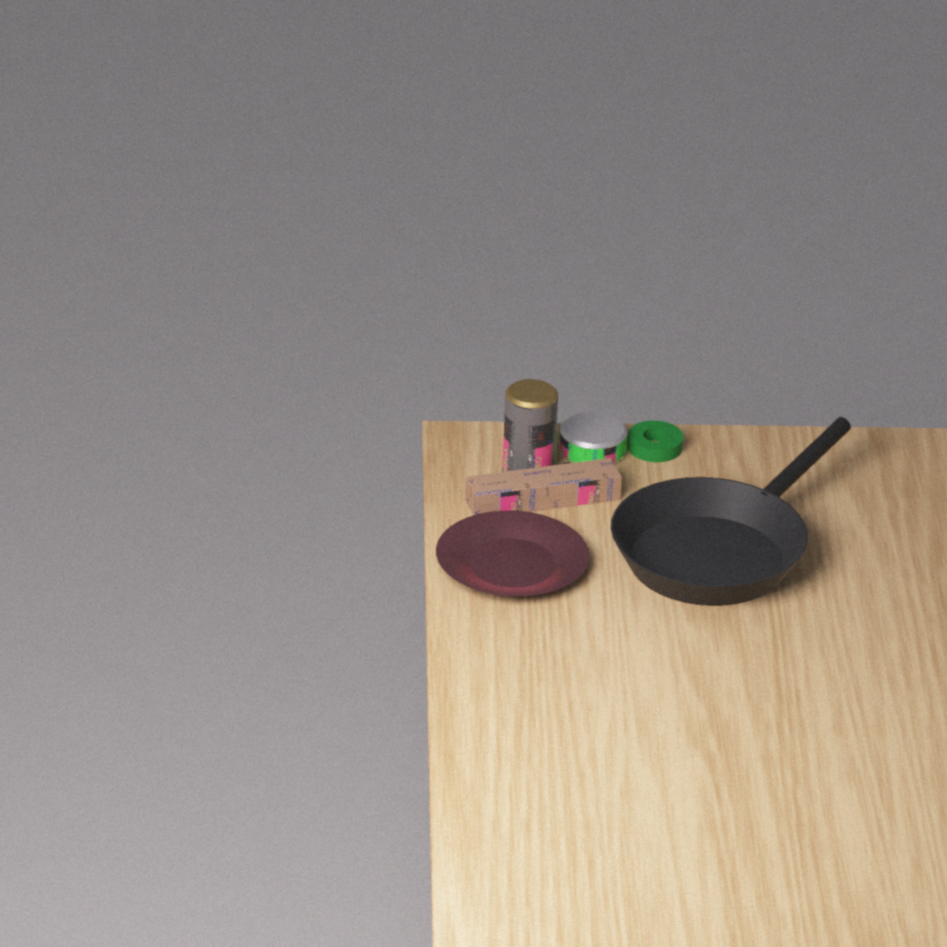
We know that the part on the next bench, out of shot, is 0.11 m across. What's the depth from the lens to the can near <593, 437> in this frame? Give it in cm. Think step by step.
Physical span: about 8.4 cm
Edge pixels: (560, 437), (626, 437)
Span in pixels = 626 - 560 = 66 px
Focal length: about 3780 px
Distance = focal length * physical span / span in pixels = 3780 * 8.4 / 66 = 481.1 cm
